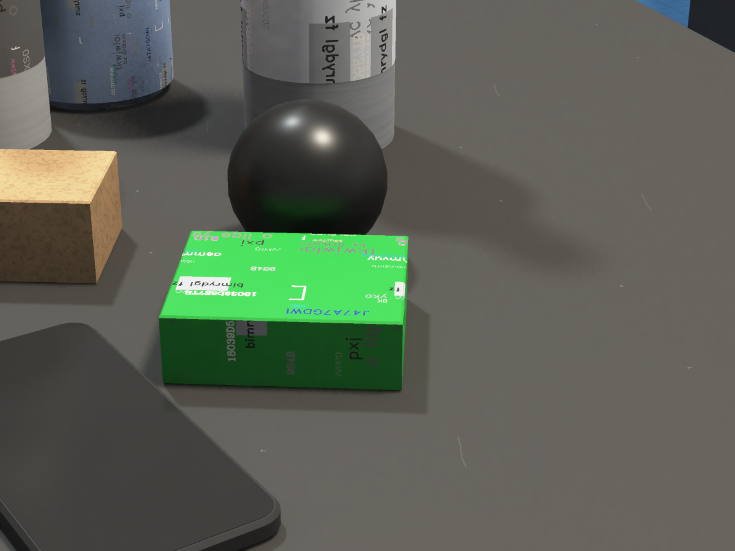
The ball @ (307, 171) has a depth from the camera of 59.5 cm.
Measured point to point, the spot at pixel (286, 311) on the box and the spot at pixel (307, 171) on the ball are 8.1 cm apart.
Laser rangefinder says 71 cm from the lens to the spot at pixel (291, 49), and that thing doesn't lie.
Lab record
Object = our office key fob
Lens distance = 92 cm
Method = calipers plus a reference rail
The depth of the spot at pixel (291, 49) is 71 cm.
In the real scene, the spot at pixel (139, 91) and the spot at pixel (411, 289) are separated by 25.3 cm, point to point.
